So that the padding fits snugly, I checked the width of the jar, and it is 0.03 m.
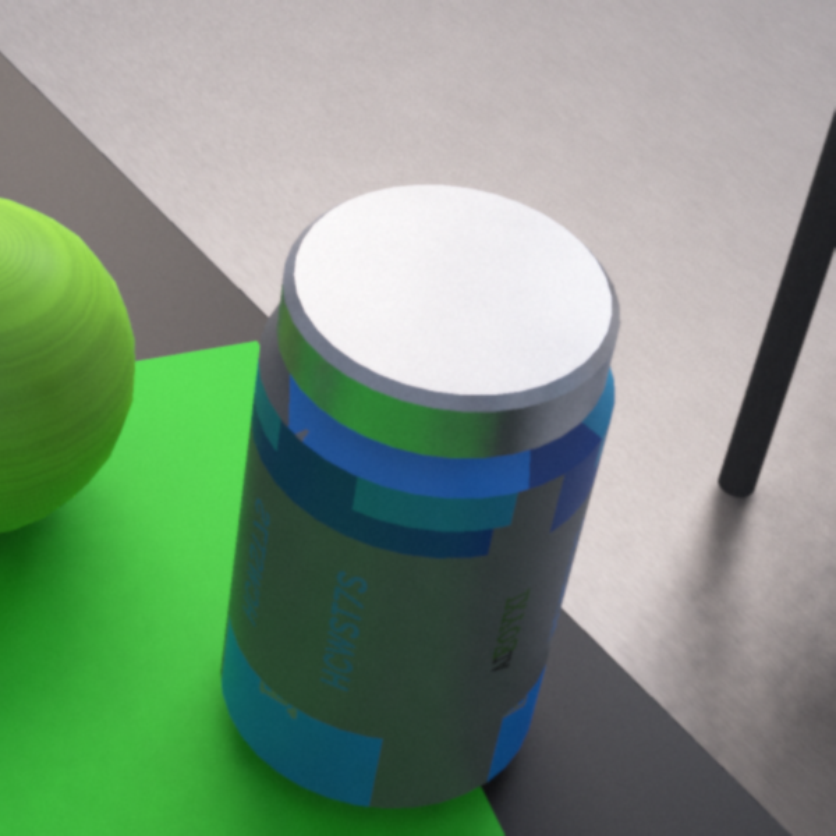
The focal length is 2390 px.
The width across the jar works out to 0.03 m.
